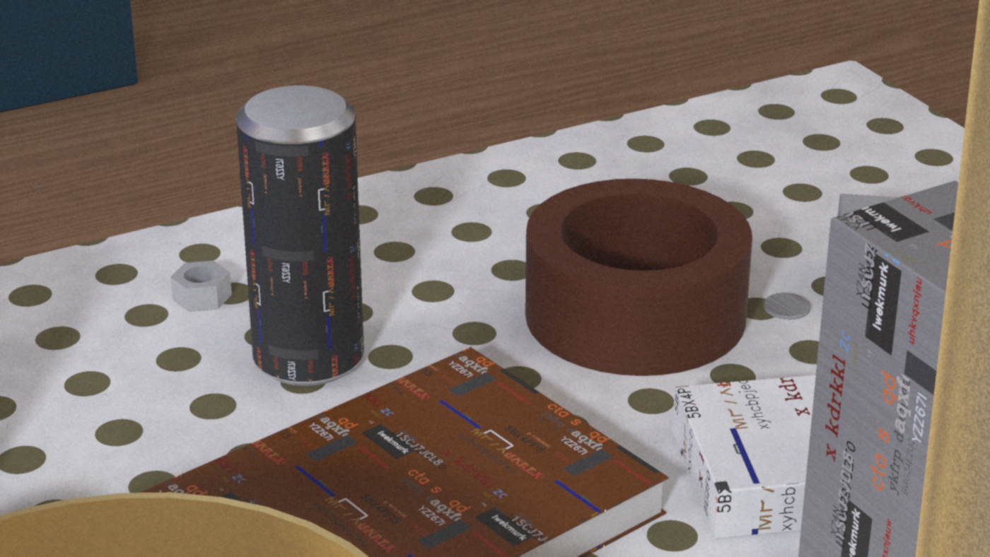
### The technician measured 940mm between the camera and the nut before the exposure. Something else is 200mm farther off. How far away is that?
1140mm.

